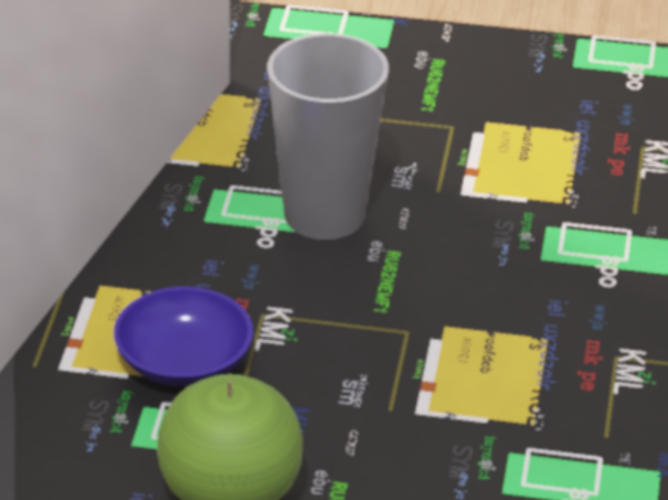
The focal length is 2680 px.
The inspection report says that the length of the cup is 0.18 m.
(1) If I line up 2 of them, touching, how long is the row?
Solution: 0.36 m
